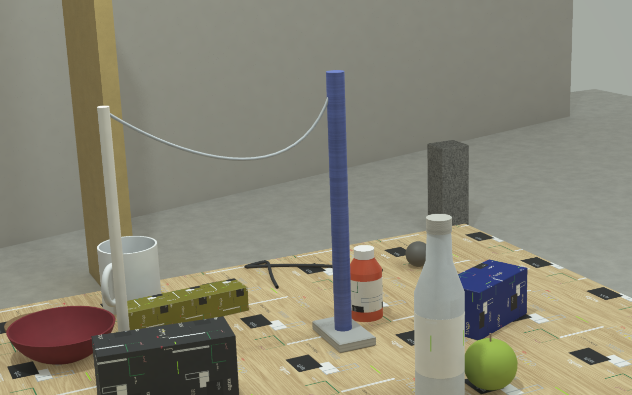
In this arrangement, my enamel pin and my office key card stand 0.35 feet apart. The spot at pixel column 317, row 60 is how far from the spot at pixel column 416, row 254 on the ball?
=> Roughly 12 feet.
